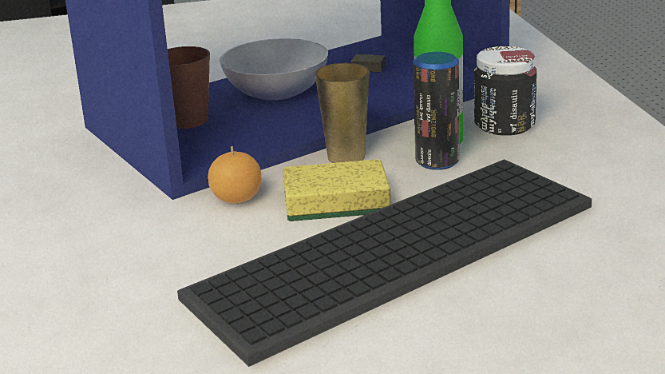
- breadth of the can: 51mm
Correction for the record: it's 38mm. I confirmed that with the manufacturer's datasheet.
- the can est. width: 38mm
